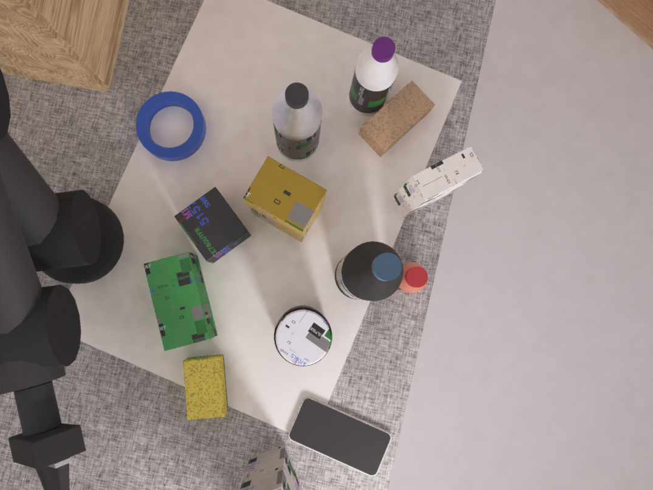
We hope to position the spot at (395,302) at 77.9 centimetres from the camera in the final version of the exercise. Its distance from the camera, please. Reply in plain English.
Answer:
It's roughly 89.5 centimetres from the lens.
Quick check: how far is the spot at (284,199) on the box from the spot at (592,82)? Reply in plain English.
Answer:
It's about 136.6 centimetres.
